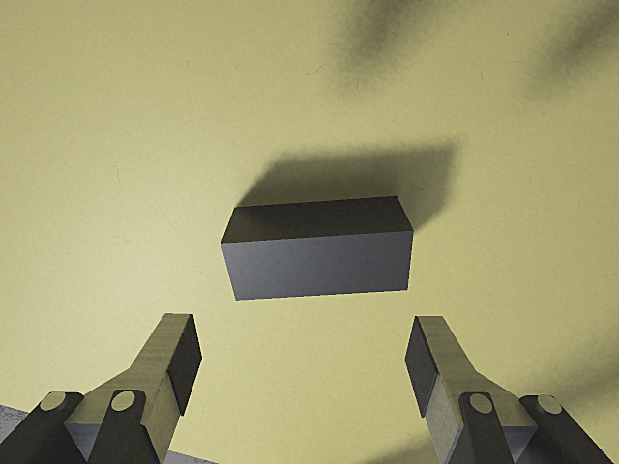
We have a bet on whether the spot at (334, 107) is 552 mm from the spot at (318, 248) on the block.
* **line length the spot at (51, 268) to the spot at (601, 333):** 338 mm
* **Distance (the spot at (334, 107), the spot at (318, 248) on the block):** 60 mm
